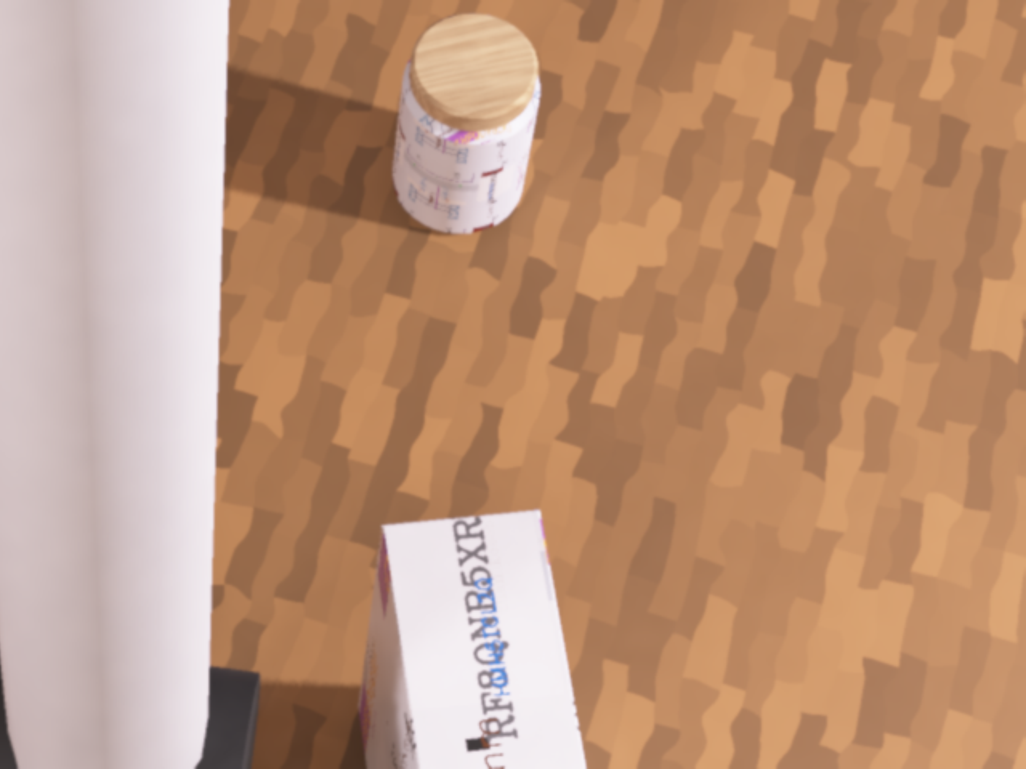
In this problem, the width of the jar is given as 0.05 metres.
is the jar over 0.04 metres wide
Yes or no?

Yes.

